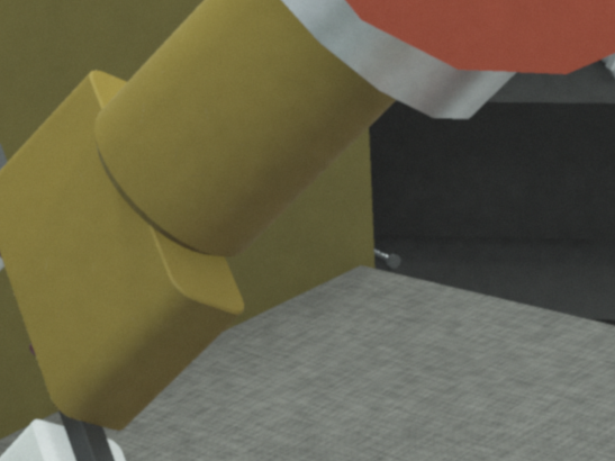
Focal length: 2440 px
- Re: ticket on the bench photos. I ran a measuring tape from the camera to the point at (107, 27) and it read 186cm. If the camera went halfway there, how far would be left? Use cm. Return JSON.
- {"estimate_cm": 93}
